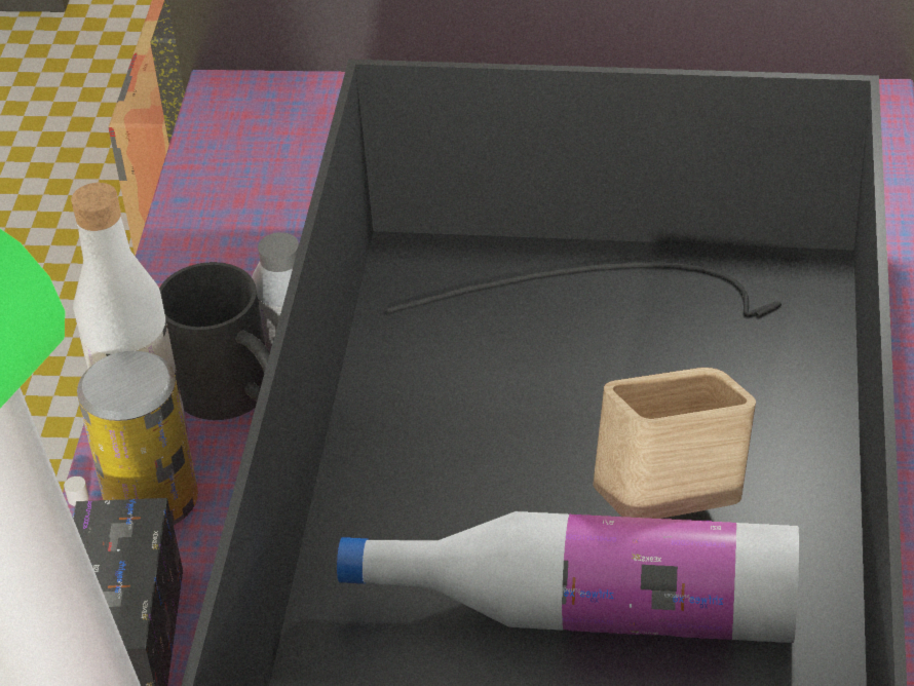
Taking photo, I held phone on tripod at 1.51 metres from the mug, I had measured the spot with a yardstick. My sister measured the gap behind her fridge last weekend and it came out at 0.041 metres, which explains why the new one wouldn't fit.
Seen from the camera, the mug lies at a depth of 1.51 metres.
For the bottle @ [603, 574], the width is 0.07 metres.
